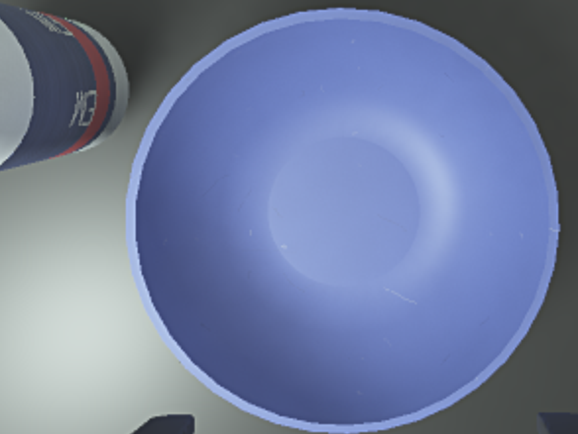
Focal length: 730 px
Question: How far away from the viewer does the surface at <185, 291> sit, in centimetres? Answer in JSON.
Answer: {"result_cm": 25.3}

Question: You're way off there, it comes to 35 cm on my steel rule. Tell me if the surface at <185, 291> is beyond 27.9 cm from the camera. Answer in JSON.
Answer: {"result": true}

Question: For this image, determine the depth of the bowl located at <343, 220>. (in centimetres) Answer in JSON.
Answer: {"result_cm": 37}

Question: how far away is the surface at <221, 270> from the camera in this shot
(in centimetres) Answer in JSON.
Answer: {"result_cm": 36.6}

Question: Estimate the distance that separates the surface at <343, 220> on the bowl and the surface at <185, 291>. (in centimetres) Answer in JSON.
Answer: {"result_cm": 8.5}

